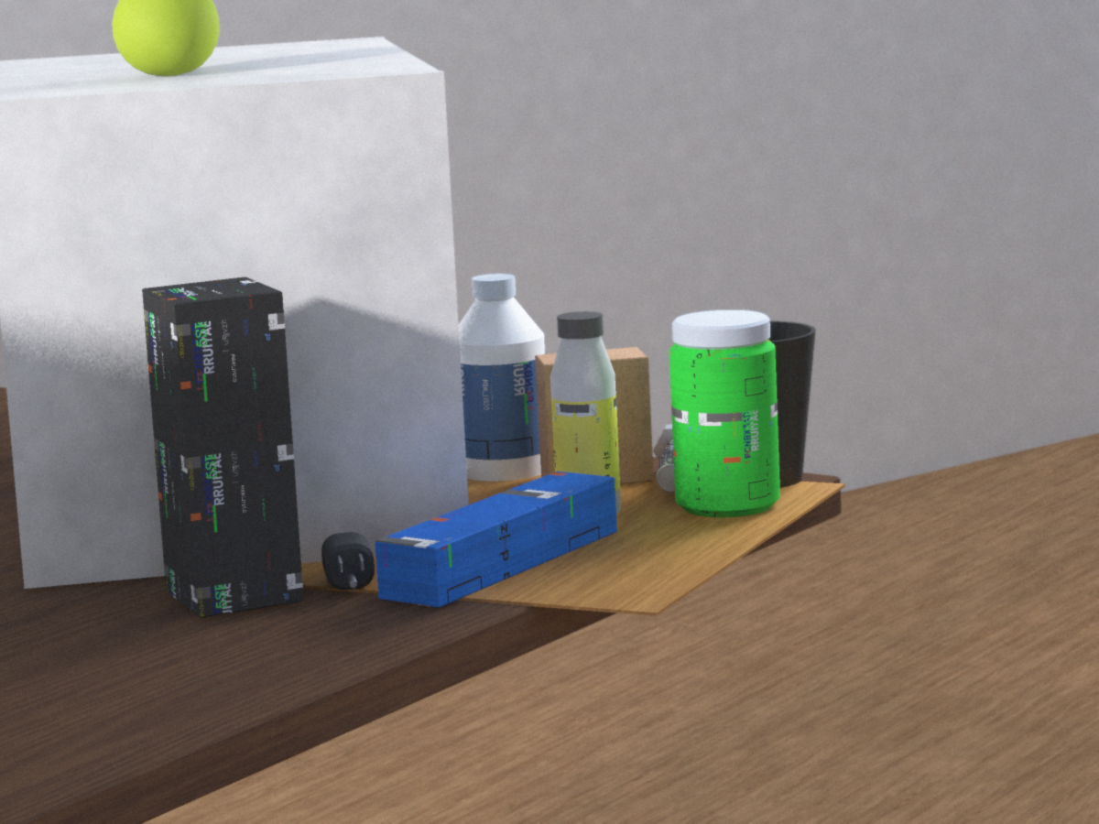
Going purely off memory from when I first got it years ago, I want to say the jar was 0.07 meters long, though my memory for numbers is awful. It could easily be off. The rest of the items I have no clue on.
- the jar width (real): 0.07 meters
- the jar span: 0.13 meters
